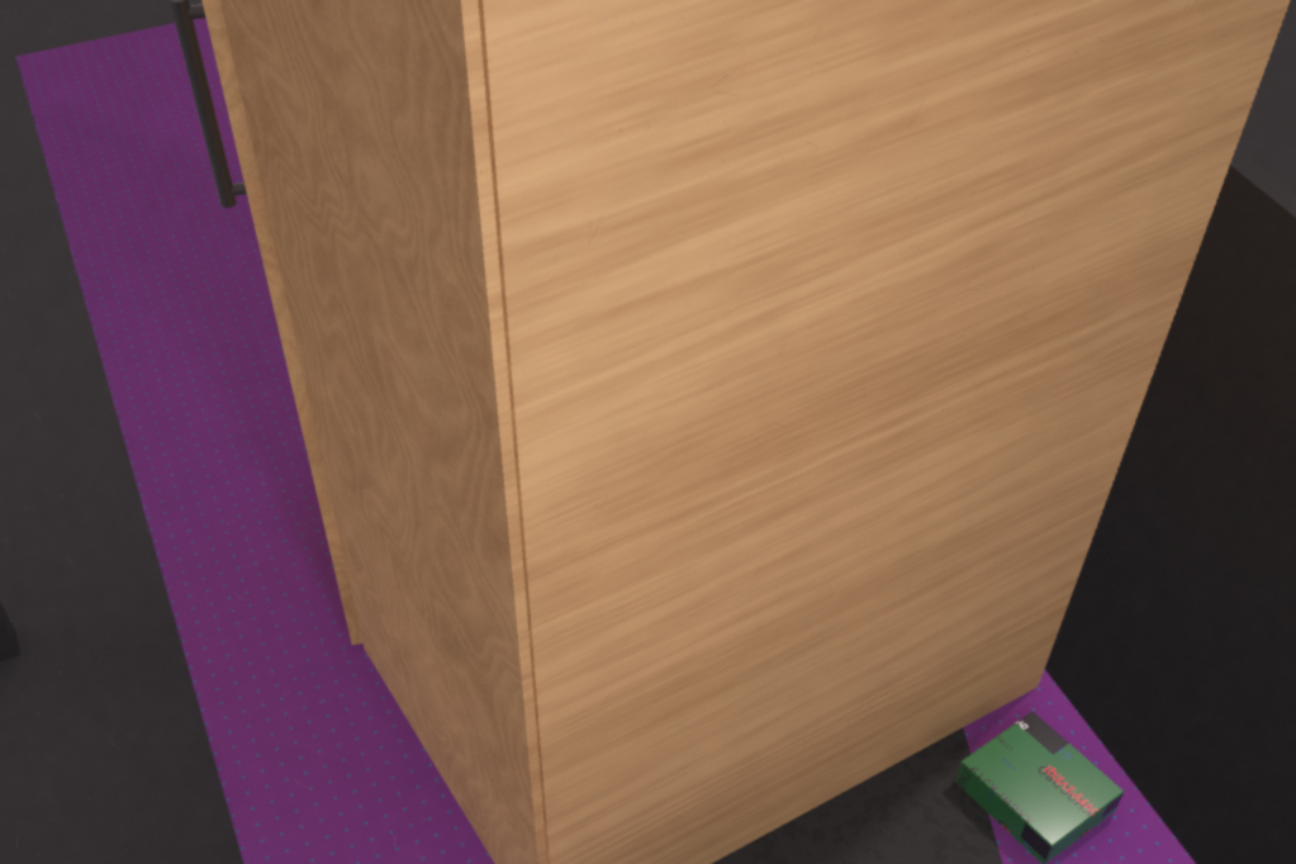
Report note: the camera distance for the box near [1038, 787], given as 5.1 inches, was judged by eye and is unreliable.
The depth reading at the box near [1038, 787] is 37.7 inches.
